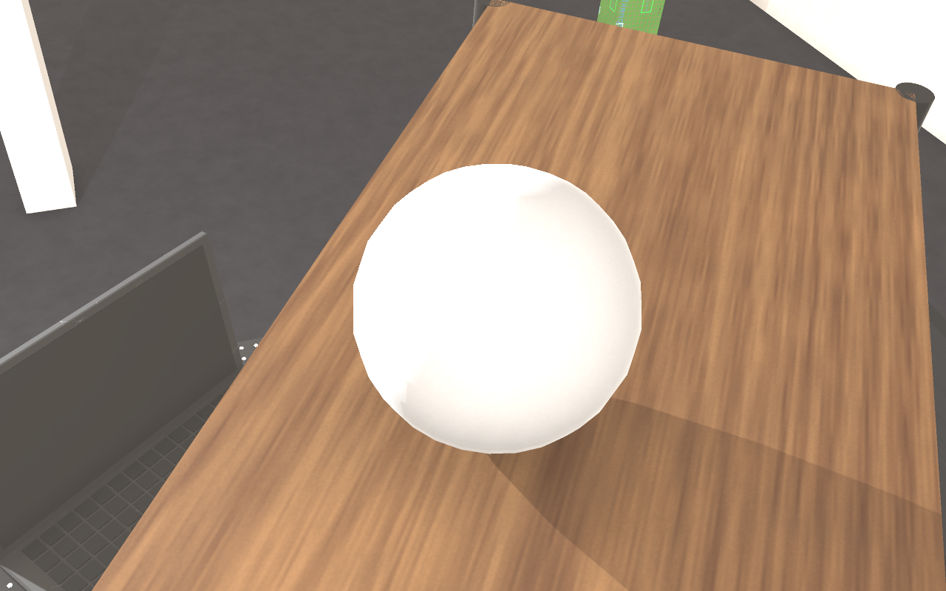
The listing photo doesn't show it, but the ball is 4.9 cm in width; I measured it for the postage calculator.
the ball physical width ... 4.9 cm.
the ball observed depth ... 14.5 cm.
